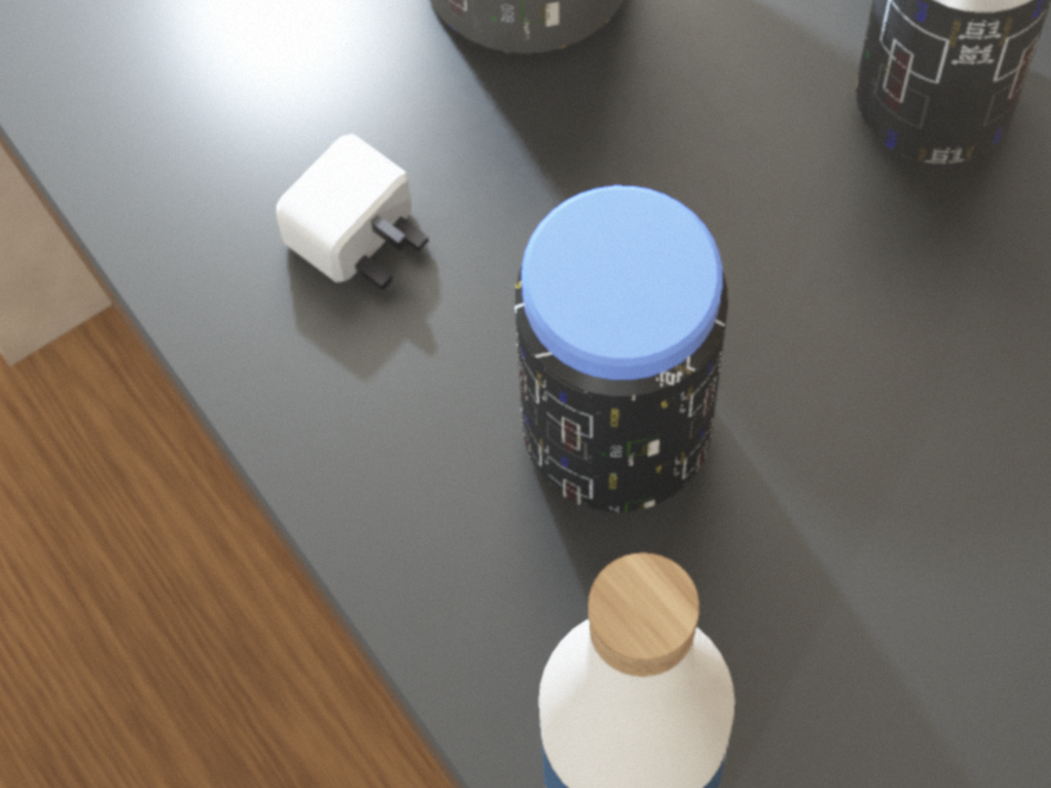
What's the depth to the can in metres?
0.854 m.
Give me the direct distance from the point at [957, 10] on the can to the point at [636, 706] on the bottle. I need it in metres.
0.311 m.
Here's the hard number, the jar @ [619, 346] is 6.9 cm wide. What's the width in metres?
0.069 m.
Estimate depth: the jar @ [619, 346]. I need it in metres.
0.776 m.
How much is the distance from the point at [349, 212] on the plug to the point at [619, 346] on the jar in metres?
0.179 m.
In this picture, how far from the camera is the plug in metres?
0.912 m.
